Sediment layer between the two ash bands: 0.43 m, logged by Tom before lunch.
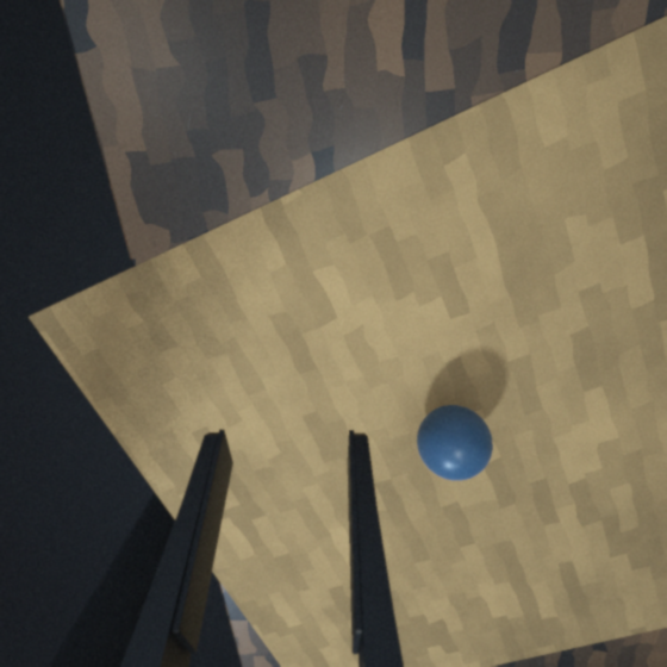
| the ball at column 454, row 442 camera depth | 0.22 m. |
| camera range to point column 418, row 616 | 0.31 m. |
